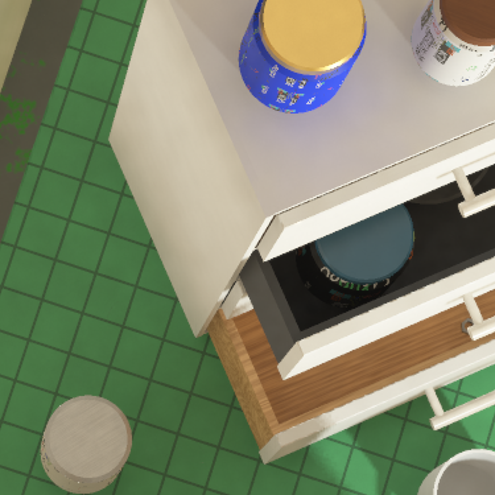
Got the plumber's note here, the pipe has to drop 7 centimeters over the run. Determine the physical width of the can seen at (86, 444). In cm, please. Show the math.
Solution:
Distance from the camera ~ 276.4 cm
Edge pixels: (46, 429), (126, 461)
Size in pixels = sqrt((126 - 46)**2 + (461 - 429)**2) = 86 px
Focal length ~ 3280 px
Real size = distance from the camera * size in pixels / focal length = 276.4 * 86 / 3280 = 7.2 cm
